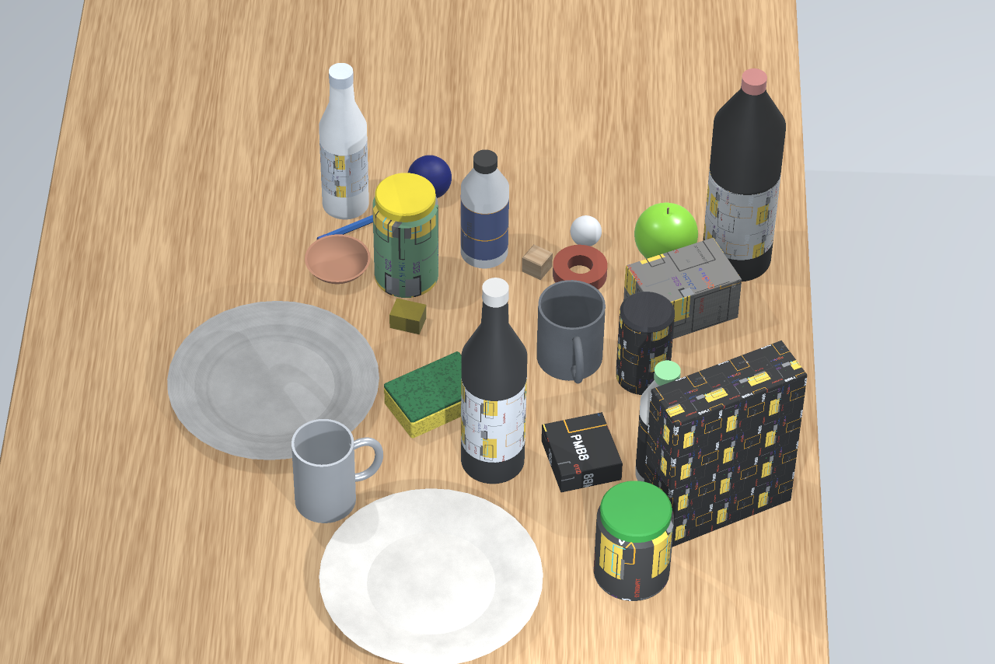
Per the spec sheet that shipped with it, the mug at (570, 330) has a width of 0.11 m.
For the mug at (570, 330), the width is 0.11 m.
